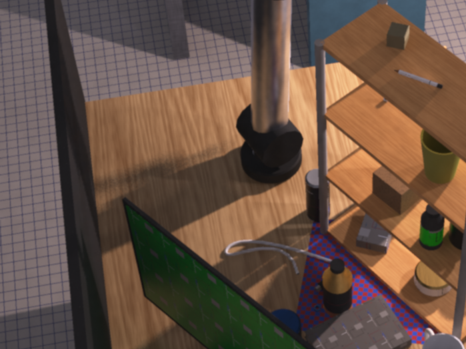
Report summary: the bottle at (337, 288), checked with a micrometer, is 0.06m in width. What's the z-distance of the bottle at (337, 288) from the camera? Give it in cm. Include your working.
Real size ≈ 6.0 cm (from the question)
Edge pixels: (323, 287), (352, 287)
Size in the image = 352 − 323 = 29 px
Focal length ≈ 1290 px
Depth = focal length × real size ÷ size in the image = 1290 × 6.0 ÷ 29 = 266.9 cm
